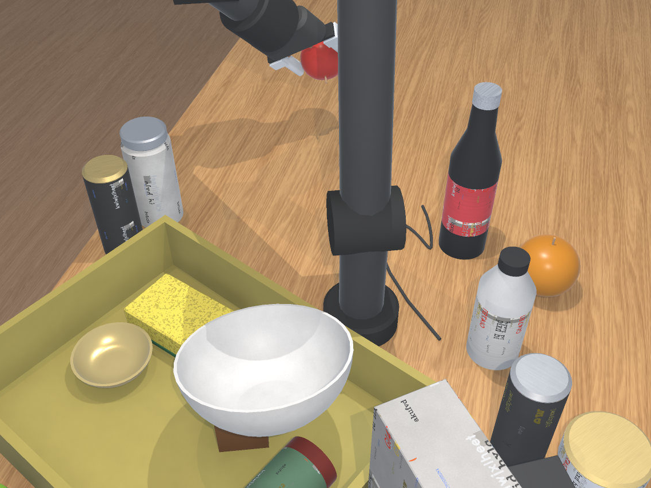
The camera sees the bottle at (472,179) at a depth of 84.4 cm.
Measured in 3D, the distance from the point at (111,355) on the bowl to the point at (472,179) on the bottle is 45.6 cm.
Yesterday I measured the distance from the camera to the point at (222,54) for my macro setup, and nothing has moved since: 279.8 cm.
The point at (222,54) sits 279.8 cm from the camera.
